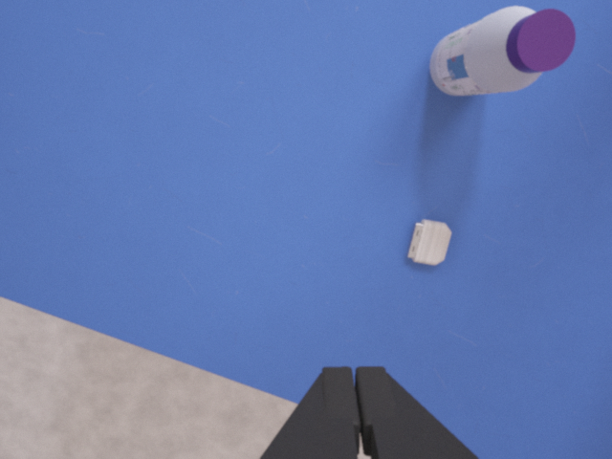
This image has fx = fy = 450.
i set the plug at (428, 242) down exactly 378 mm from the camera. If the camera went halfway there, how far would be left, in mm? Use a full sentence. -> Going by the figure you gave, it's 189 mm.
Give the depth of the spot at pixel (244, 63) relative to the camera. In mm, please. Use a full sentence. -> The spot at pixel (244, 63) has a depth from the camera of 349 mm.
